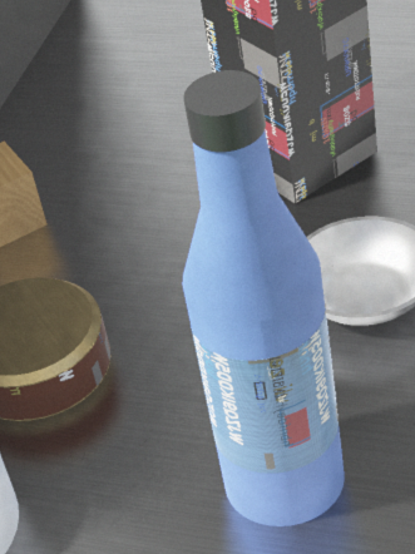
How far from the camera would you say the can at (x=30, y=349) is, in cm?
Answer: about 74.8 centimeters
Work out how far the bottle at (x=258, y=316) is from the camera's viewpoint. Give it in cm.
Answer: about 58.7 centimeters
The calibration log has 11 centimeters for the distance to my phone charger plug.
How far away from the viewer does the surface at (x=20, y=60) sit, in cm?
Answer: about 101.4 centimeters
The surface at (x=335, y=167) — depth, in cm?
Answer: about 87 centimeters
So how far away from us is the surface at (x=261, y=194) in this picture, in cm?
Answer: about 56.7 centimeters
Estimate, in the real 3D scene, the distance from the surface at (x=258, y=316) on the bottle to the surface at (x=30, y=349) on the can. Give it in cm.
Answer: about 19.9 centimeters
